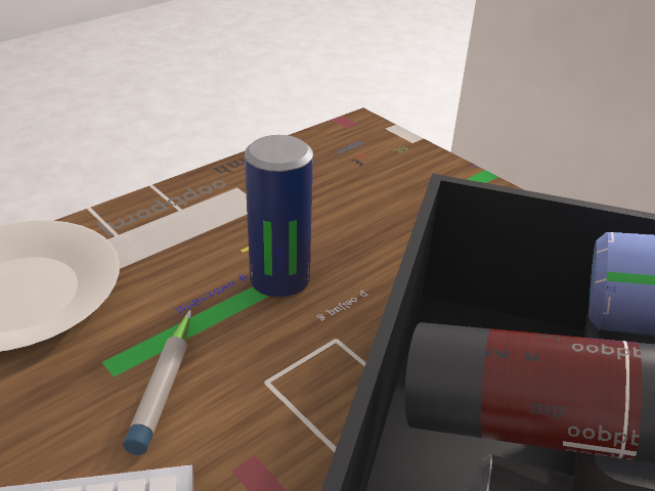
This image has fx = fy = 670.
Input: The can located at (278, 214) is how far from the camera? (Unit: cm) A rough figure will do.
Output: 52 centimetres
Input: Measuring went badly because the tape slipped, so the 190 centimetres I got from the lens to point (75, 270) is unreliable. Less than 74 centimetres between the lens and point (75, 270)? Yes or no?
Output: yes
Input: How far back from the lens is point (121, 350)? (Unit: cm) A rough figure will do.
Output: 53 centimetres
